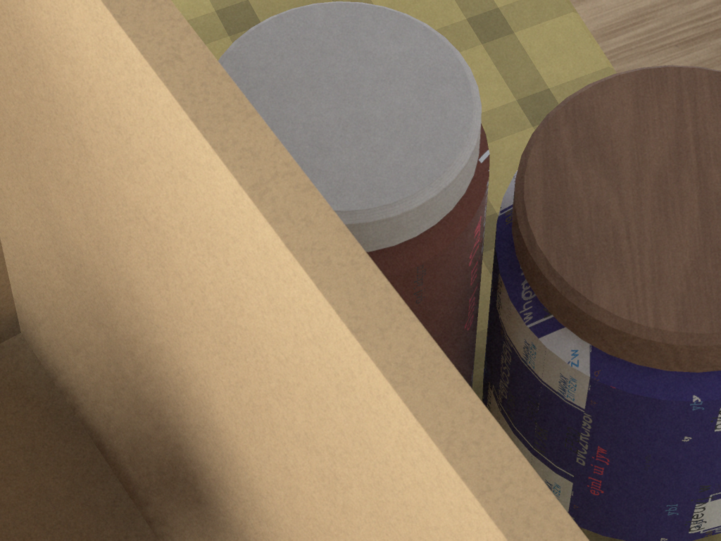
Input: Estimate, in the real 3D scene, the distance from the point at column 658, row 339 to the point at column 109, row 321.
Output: About 12 cm.
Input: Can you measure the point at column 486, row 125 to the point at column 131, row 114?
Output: About 25.6 cm apart.
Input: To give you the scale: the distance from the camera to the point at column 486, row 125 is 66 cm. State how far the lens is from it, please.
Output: The camera is 66 cm from the point at column 486, row 125.
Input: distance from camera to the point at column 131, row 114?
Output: That's 41.8 cm.
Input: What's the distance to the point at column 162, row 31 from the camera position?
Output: The depth is 39.7 cm.
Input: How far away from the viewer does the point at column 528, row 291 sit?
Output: Depth: 53.6 cm.
